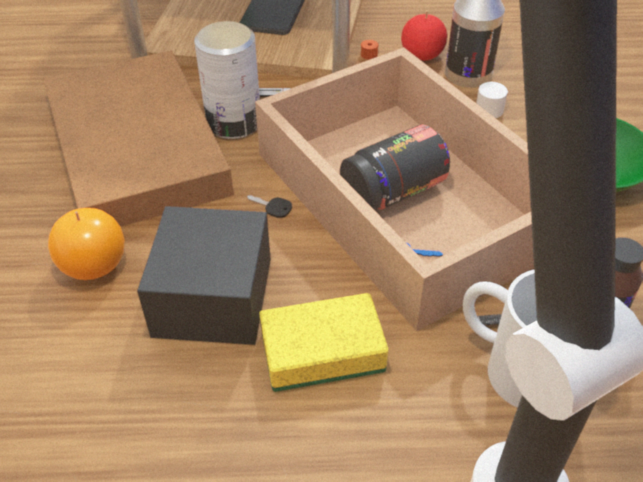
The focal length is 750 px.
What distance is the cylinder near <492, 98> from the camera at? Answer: approximately 0.891 m
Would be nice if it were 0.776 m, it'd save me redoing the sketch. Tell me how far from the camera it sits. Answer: approximately 0.891 m
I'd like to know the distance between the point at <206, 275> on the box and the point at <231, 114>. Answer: approximately 0.271 m
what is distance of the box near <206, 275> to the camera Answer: approximately 0.65 m
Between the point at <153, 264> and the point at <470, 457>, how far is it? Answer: approximately 0.315 m
